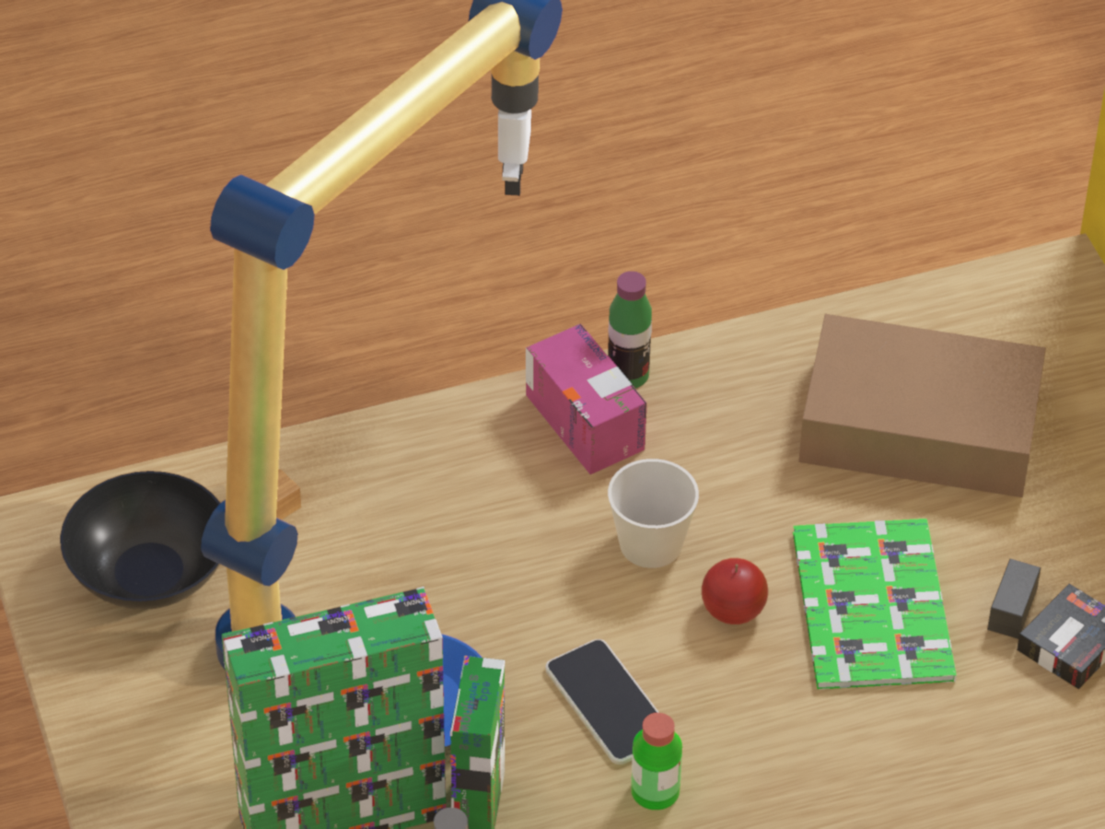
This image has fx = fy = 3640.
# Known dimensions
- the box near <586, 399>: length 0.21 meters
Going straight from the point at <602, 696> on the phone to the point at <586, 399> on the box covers 0.47 meters.
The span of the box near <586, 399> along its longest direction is 0.21 meters.
